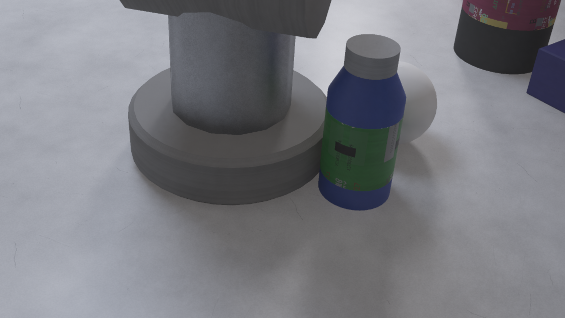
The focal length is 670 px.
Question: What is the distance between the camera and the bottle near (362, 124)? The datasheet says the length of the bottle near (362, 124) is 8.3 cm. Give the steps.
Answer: Real size = 8.3 cm (from the question)
Opposite edges: (347, 209), (376, 35)
Apparent size = sqrt((376 - 347)**2 + (209 - 35)**2) = 176 px
Distance = focal length * real size / apparent size = 670 * 8.3 / 176 = 31.6 cm
